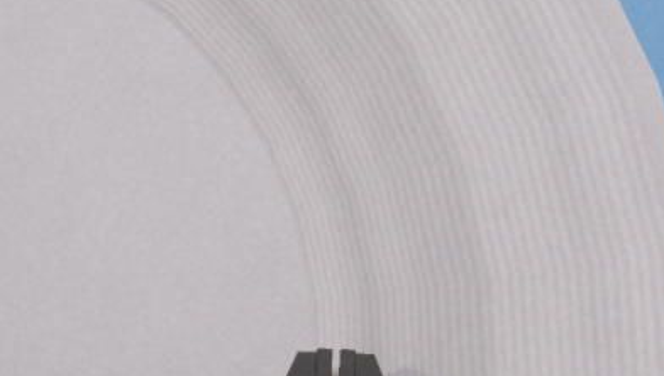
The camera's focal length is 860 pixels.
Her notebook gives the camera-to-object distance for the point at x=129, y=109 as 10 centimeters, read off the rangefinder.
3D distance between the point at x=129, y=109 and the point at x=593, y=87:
5.2 centimeters
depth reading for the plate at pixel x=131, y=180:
9.9 centimeters
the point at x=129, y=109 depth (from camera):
10 centimeters
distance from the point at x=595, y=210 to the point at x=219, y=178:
4.1 centimeters
